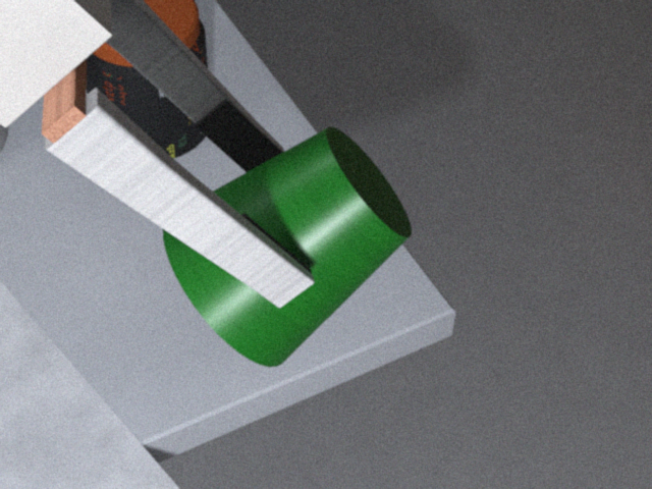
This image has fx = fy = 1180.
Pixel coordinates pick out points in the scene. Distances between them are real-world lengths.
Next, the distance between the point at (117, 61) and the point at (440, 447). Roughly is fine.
112 cm.

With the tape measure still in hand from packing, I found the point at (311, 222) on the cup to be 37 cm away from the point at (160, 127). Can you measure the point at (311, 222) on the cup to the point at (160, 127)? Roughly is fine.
37 cm.

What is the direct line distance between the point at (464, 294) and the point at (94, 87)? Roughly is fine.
118 cm.

